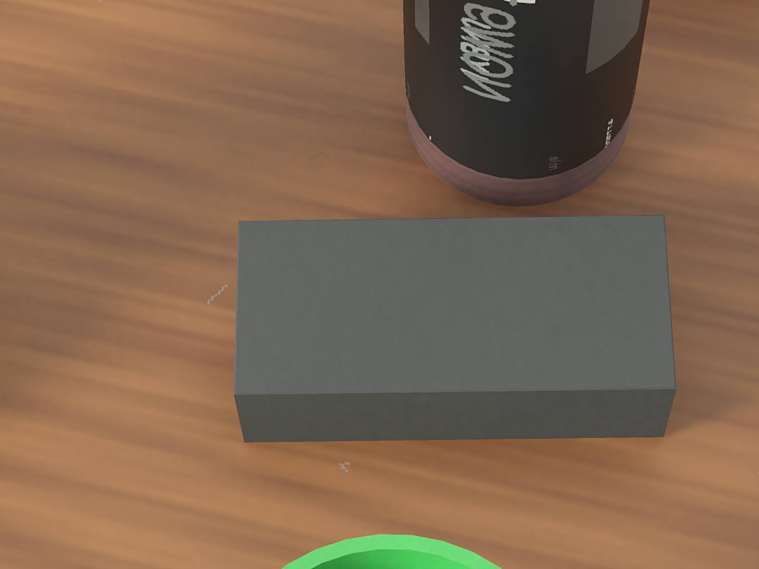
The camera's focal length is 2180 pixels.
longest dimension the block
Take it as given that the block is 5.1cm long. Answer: 5.1cm, as you mentioned.
